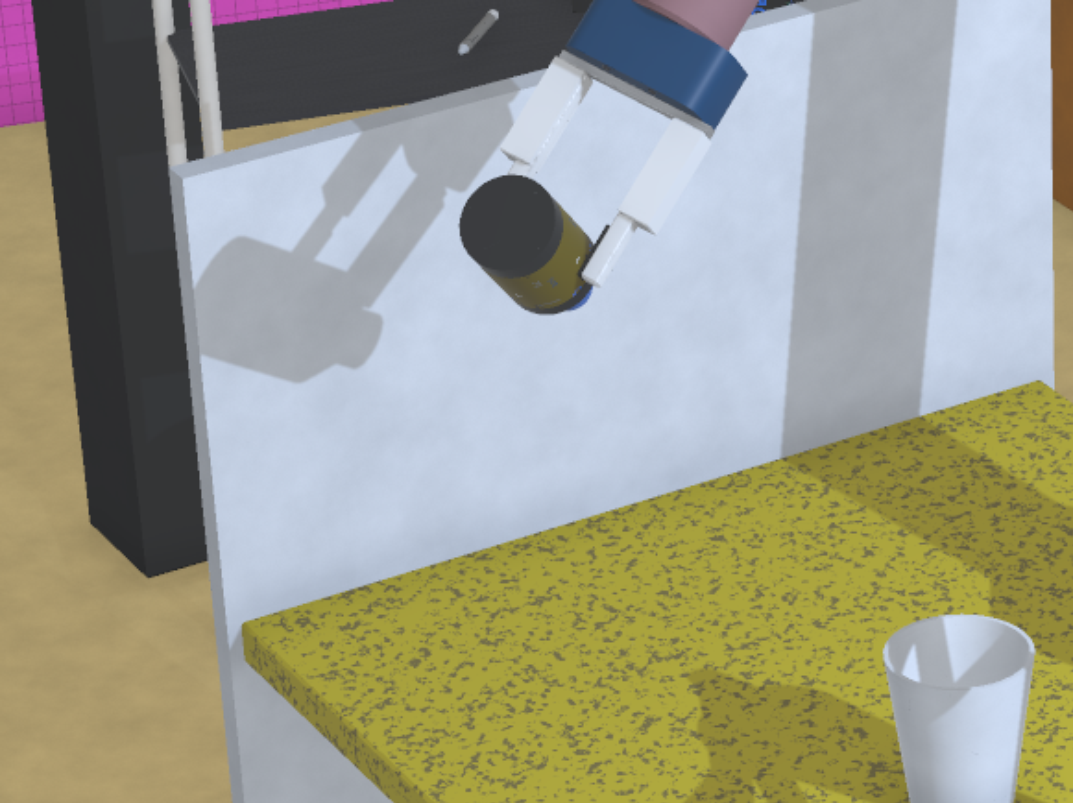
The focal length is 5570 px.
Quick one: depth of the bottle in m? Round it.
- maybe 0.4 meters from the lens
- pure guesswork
3.3 meters

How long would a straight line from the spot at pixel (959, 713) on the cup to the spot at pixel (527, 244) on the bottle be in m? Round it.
0.4 meters

